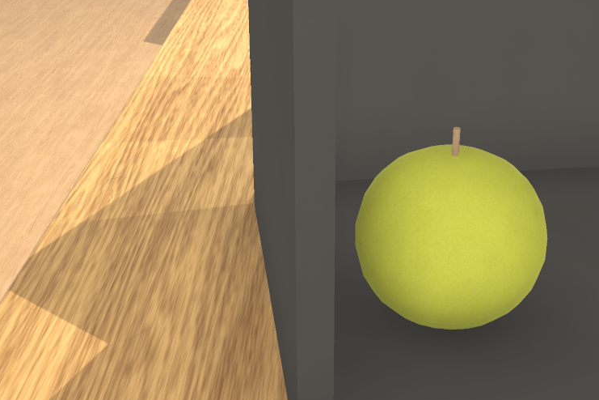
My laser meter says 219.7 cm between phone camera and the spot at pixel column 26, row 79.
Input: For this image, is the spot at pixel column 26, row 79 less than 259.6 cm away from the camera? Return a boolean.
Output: True
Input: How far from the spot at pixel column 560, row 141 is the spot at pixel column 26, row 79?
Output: 196.4 cm.
